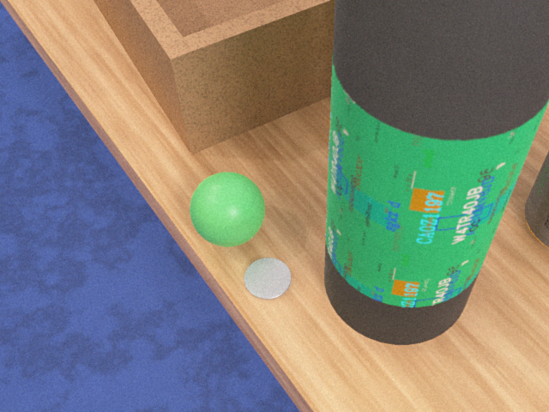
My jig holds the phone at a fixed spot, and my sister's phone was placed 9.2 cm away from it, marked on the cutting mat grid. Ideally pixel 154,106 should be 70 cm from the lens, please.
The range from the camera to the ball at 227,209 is 33.2 cm.
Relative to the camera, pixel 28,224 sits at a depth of 138.2 cm.
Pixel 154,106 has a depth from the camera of 42.8 cm.
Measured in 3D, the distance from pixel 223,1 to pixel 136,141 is 14.1 cm.
